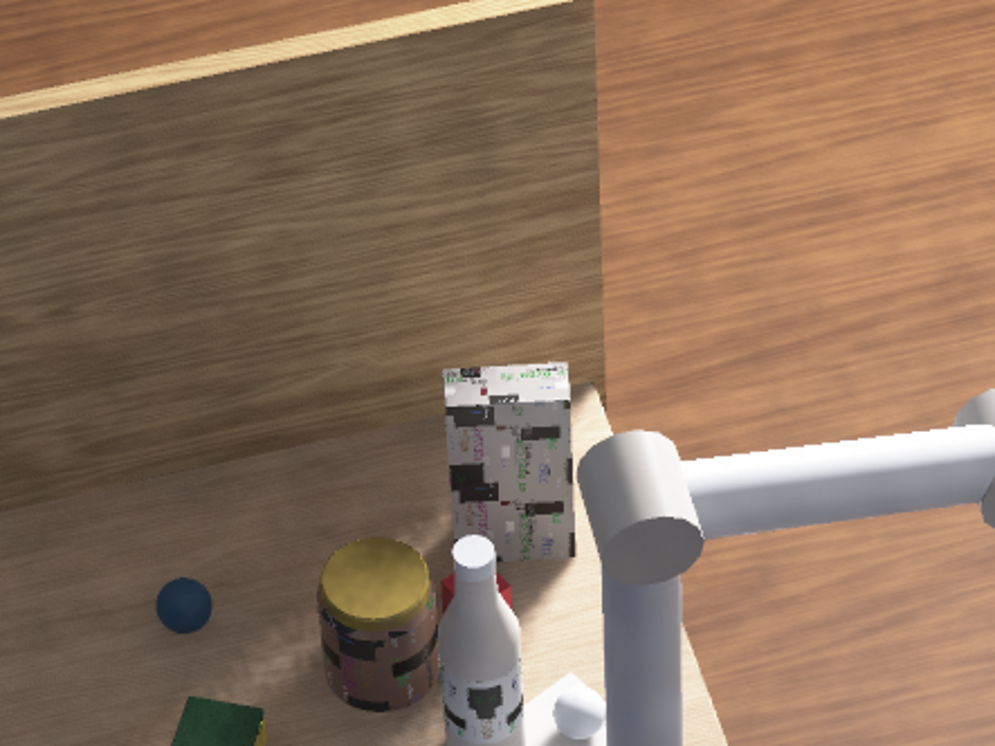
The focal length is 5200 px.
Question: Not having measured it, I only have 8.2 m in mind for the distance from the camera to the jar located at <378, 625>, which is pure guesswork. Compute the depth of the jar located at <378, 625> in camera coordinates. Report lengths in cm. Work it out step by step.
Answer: Real size: about 13.3 cm
Opposite edges: (371, 537), (385, 710)
Size in pixels = sqrt((385 - 371)^2 + (710 - 537)^2) = 174 px
Depth = focal length * real size / size in pixels = 5200 * 13.3 / 174 = 397.5 cm
